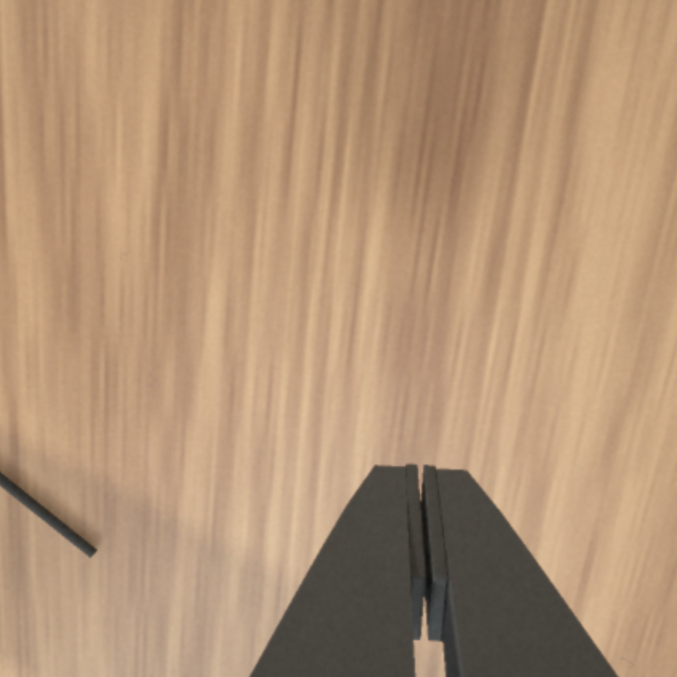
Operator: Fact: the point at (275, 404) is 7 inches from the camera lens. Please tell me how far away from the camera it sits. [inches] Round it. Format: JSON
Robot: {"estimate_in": 7}
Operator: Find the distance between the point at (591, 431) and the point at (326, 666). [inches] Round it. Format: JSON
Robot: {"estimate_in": 5}
